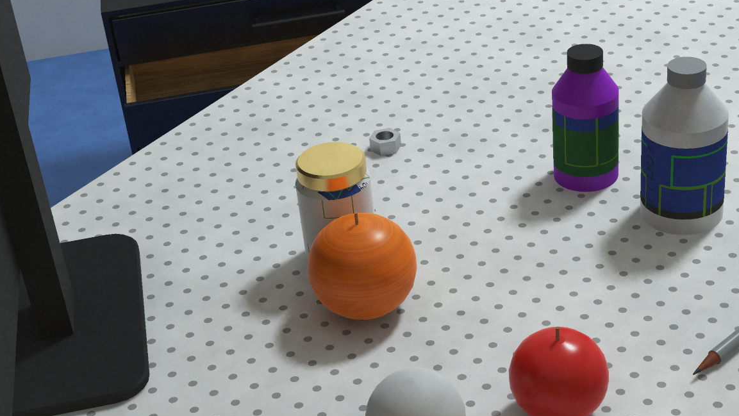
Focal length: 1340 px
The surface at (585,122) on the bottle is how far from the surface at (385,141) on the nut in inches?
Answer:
8 inches
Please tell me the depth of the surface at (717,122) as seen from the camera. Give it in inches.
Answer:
41 inches
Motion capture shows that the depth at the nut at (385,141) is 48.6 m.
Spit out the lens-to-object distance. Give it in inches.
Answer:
It looks closer to 48.6 inches, so I'd double-check that 48.6 m.
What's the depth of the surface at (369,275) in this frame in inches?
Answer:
38.8 inches
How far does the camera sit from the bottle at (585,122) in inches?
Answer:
44.1 inches
